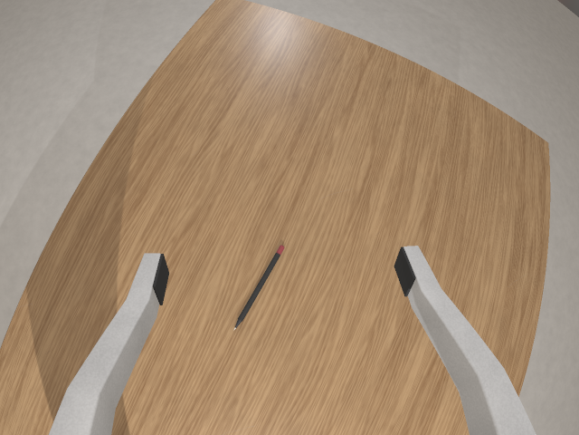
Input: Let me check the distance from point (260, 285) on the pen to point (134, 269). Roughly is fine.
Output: About 17 centimeters
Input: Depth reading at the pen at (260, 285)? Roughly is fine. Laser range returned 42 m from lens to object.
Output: That 42 m doesn't fit this picture. I'd estimate 42 centimeters.
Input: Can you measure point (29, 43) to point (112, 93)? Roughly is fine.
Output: About 93 centimeters
